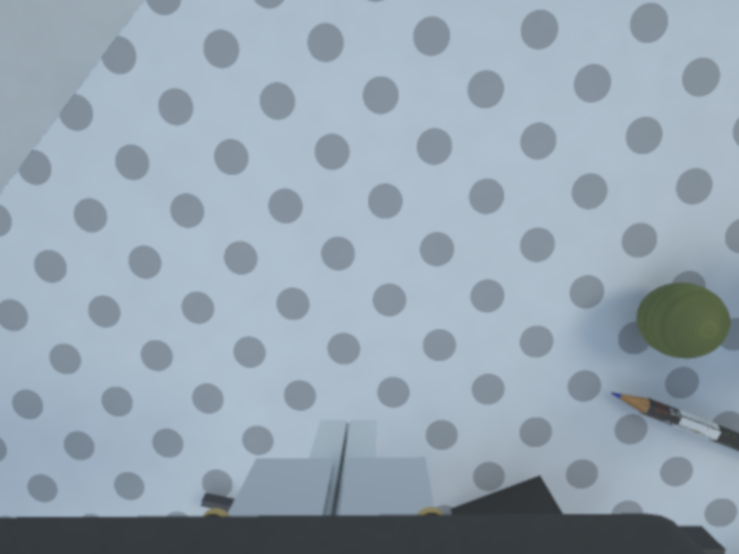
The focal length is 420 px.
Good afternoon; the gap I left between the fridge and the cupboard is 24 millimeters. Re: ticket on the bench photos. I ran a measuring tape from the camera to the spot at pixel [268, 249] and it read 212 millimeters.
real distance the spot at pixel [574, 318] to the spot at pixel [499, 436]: 73 millimeters
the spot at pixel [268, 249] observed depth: 212 millimeters
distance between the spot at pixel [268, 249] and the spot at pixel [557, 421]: 175 millimeters
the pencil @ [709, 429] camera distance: 206 millimeters
